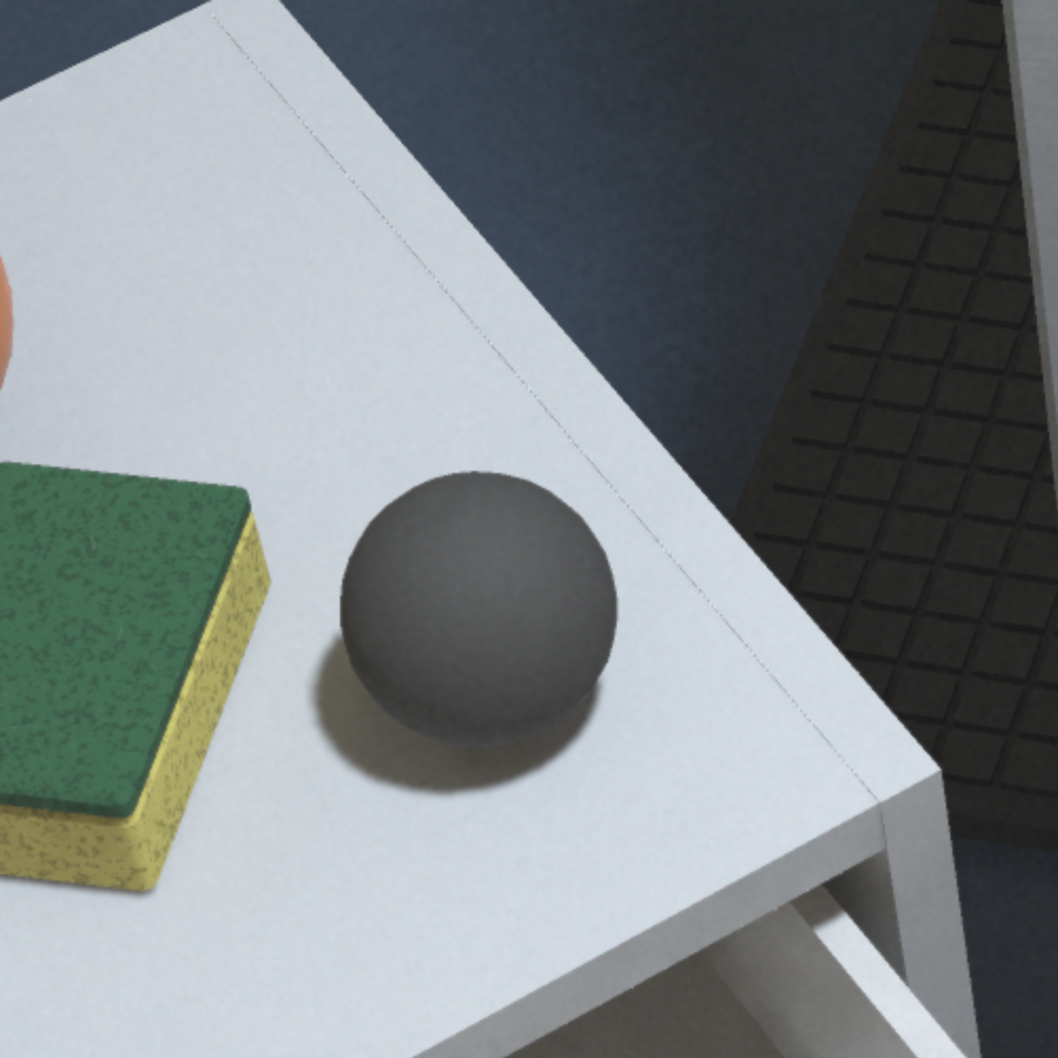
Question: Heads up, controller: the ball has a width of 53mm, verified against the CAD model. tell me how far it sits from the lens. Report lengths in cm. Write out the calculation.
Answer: Real size = 5.3 cm, as given
Endpoints: (341, 609), (615, 609)
Apparent size = 615 − 341 = 274 px
Focal length ≈ 5930 px
Depth = focal length × real size / apparent size = 5930 × 5.3 / 274 = 114.7 cm
